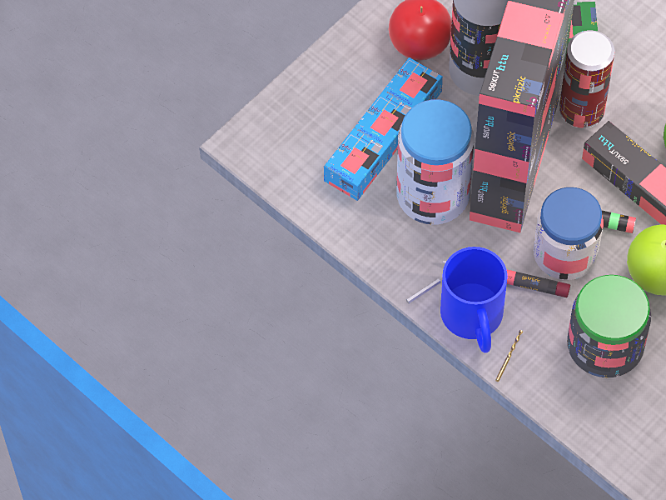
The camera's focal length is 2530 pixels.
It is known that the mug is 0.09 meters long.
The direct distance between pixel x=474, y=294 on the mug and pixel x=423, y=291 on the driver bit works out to 0.05 meters.
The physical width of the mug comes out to 0.06 meters.
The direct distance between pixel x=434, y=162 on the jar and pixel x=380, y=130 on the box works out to 0.14 meters.
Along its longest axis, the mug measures 0.09 meters.
